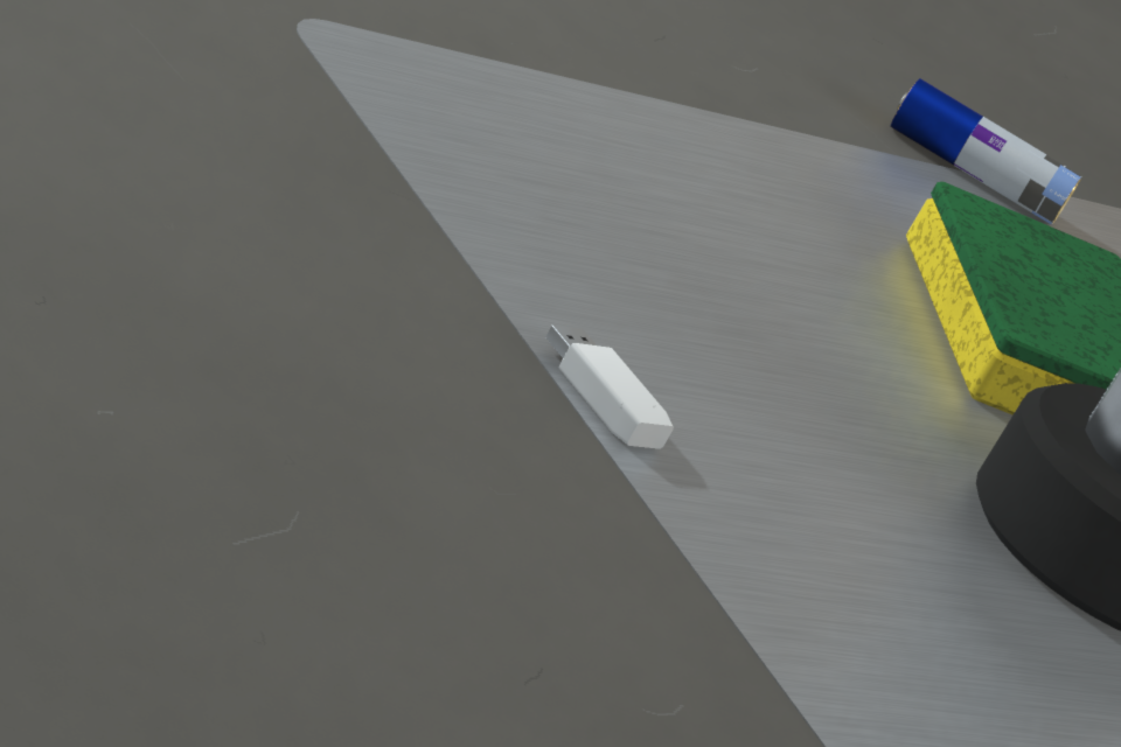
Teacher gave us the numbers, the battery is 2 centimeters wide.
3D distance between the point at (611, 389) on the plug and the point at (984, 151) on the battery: 35.3 centimeters.
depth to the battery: 128.4 centimeters.
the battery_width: 2 centimeters.
